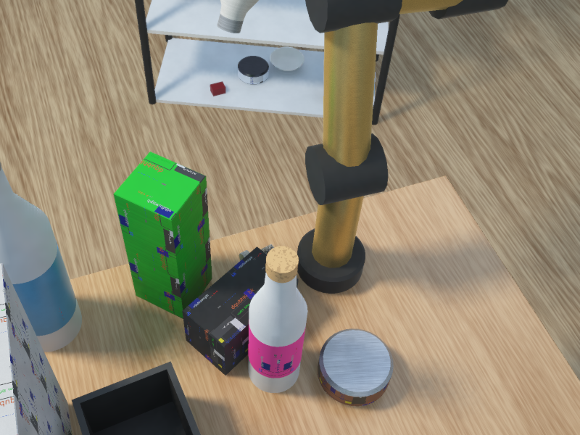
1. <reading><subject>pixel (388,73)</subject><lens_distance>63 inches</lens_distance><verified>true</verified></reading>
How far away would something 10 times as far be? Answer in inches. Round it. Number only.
630
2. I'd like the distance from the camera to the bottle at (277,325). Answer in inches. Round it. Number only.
22
